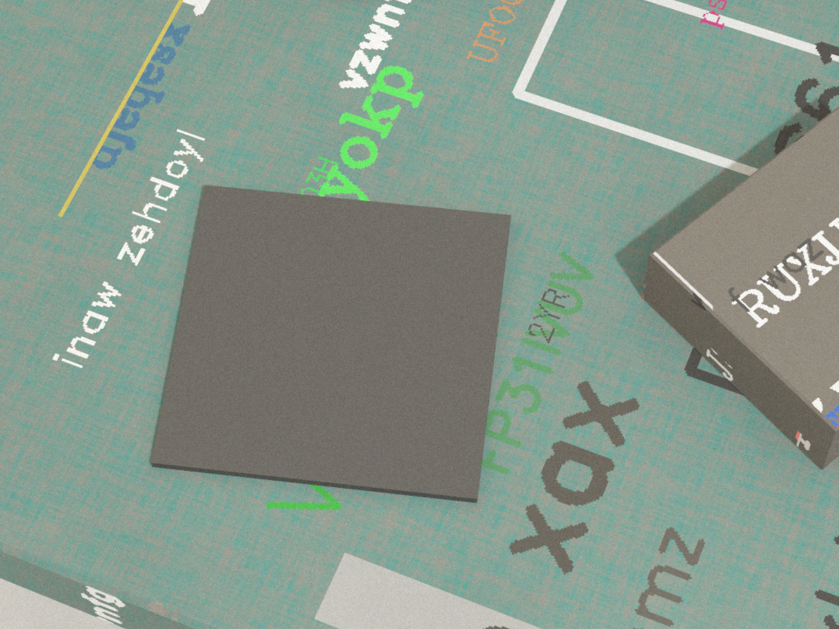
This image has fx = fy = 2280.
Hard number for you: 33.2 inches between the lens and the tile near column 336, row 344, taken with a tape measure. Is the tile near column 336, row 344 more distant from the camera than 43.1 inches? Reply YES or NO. NO.
